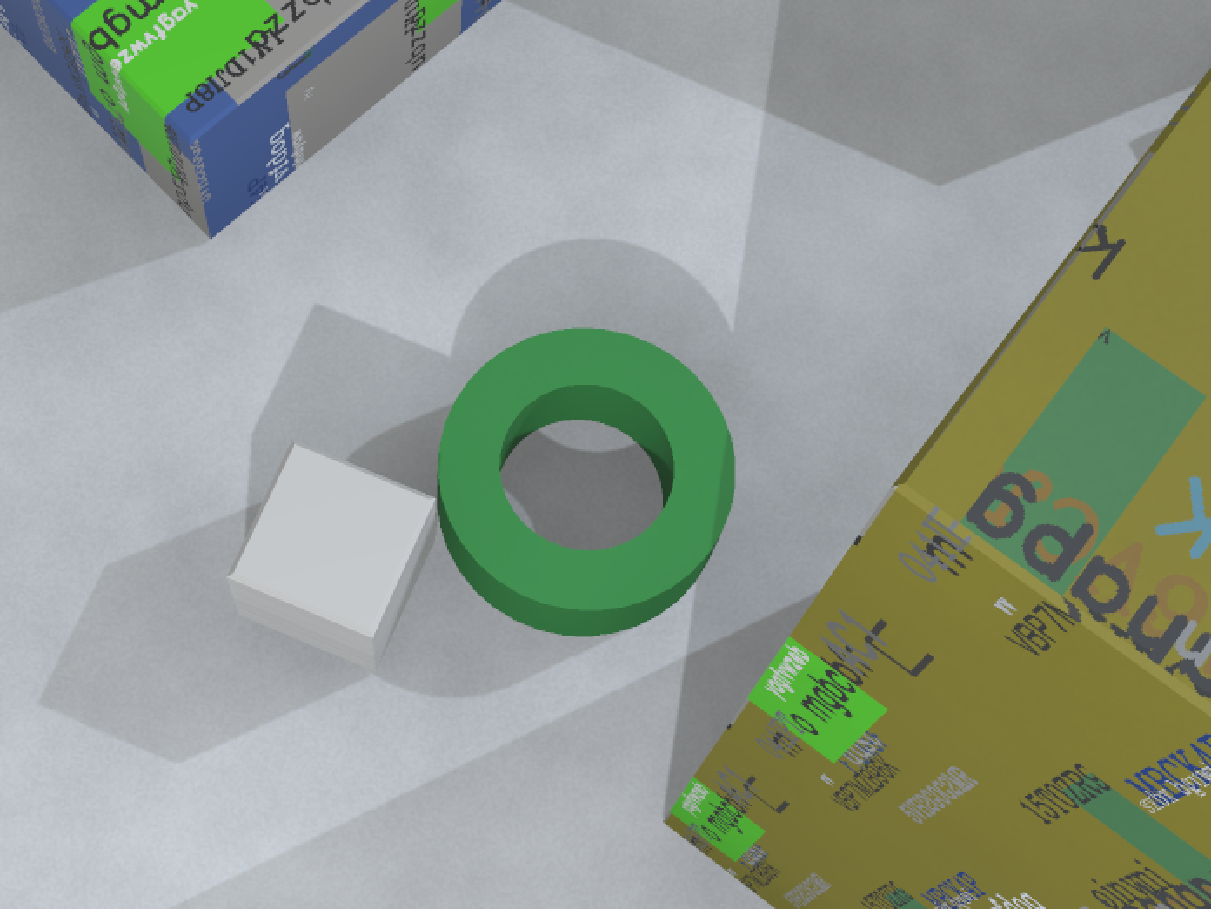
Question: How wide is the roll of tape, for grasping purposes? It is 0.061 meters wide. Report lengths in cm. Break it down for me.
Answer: Real size = 6.1 cm (your figure)
So the width is 6.1 cm.
